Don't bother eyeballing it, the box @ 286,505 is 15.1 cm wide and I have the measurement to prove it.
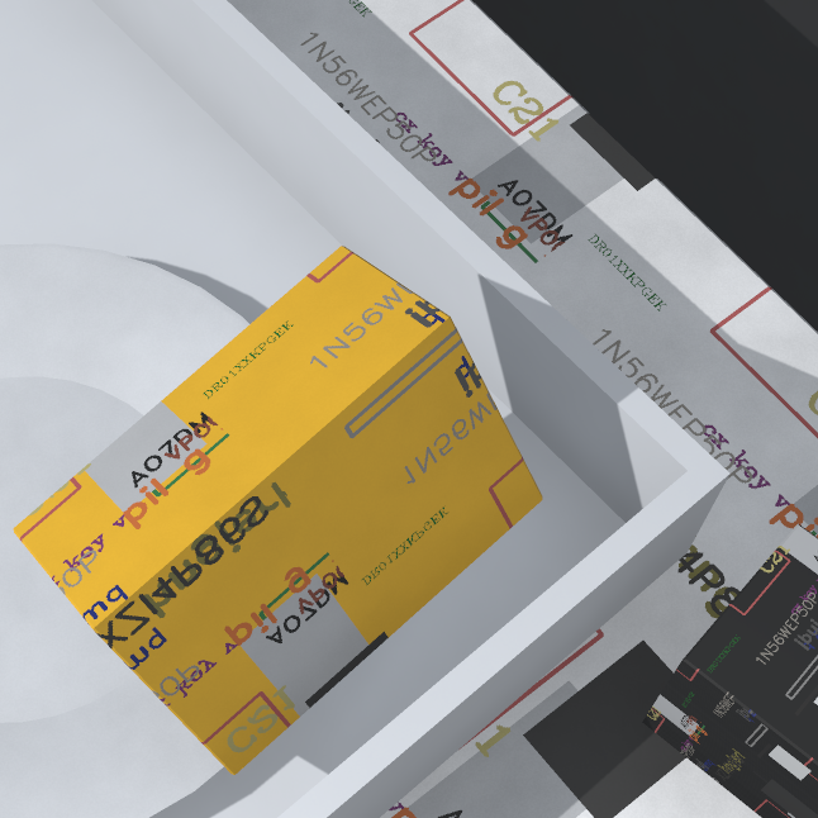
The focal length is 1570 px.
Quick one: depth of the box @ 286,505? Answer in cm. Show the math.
True size = 15.1 cm (as stated)
Endpoints: (119, 656), (468, 354)
Size in pixels = sqrt((468 - 119)^2 + (656 - 354)^2) = 462 px
Distance from the camera = focal length * true size / size in pixels = 1570 * 15.1 / 462 = 51.3 cm
